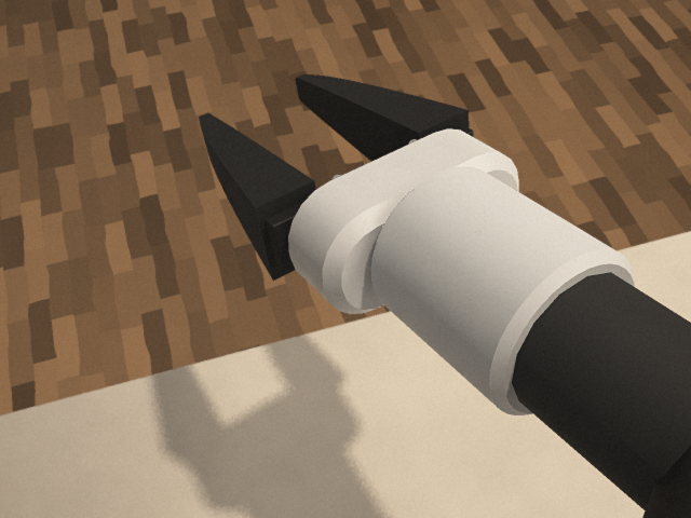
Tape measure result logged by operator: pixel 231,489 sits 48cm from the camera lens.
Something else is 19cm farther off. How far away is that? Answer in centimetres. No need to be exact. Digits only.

67

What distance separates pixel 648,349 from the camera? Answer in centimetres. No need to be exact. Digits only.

21

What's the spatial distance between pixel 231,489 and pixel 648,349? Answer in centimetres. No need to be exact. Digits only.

33

